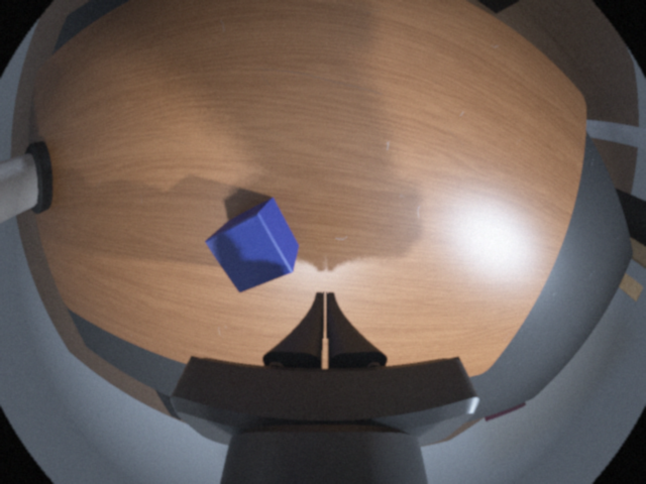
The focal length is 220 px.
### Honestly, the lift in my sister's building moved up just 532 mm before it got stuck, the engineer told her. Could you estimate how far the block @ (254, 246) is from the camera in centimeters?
10.7

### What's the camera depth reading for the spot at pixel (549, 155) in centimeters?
11.4

